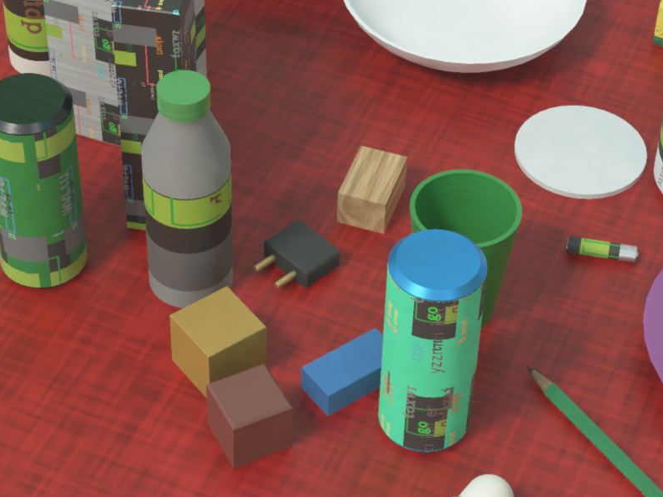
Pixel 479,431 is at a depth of 1098mm.
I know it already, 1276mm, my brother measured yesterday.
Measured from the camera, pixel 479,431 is 1276mm away.
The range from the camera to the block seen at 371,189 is 1396mm.
